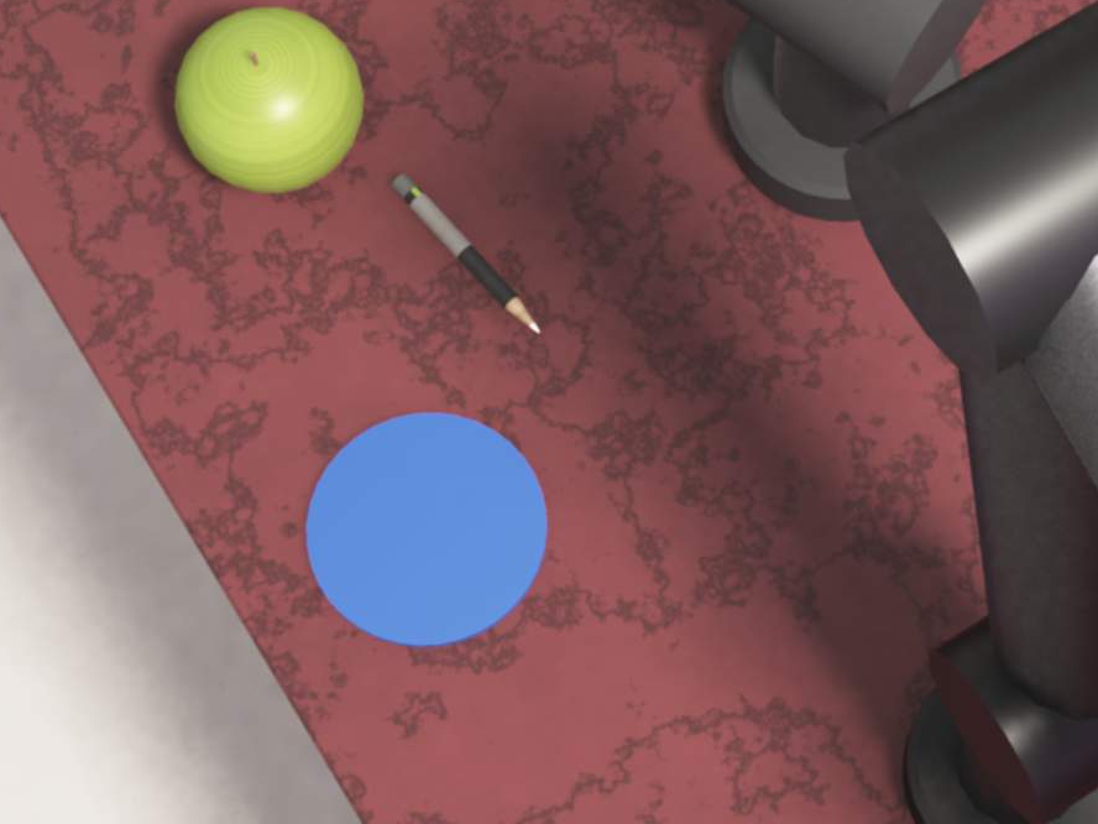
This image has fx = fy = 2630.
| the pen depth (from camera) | 117.3 centimeters |
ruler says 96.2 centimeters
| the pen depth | 96.2 centimeters |
